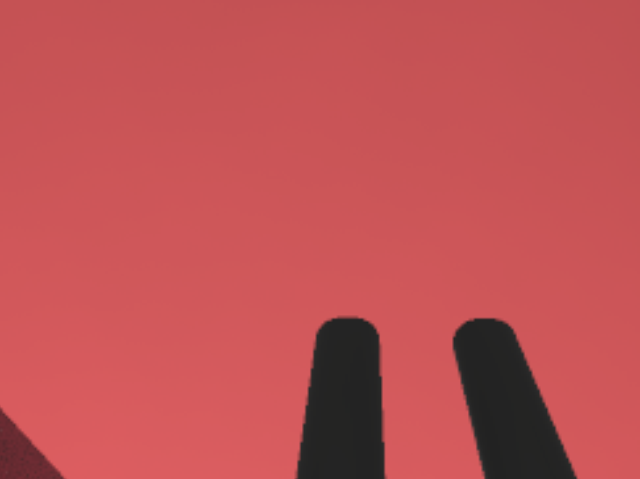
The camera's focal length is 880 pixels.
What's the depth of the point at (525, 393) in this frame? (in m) The camera depth at the point at (525, 393) is 0.13 m.
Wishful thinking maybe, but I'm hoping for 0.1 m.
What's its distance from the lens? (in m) Along the camera's viewing axis, the point at (525, 393) is 0.13 m out.
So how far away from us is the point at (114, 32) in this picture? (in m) Relative to the camera, the point at (114, 32) sits at a depth of 0.3 m.
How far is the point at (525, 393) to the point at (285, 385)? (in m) From the point at (525, 393) to the point at (285, 385) it is 0.21 m.
